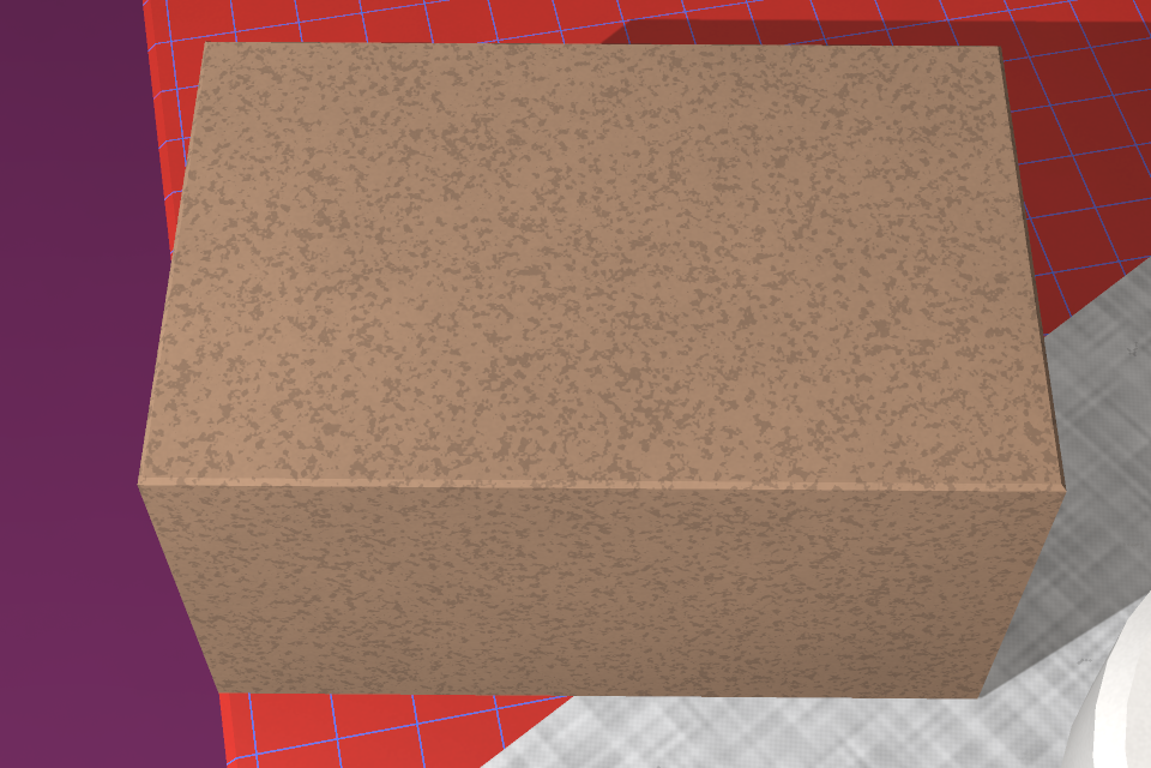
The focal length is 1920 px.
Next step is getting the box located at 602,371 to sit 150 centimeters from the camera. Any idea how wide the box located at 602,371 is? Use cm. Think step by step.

Distance from the camera ≈ 28.6 cm
Endpoints: (154, 367), (1047, 373)
Span in the image = sqrt((1047 - 154)^2 + (373 - 367)^2) = 893 px
Actual span = distance from the camera * span in the image / focal length = 28.6 * 893 / 1920 = 13.3 cm
